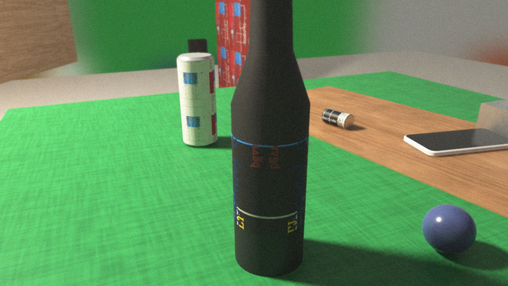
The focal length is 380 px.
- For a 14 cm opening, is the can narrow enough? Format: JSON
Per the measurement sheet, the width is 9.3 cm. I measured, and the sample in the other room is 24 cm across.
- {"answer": true}
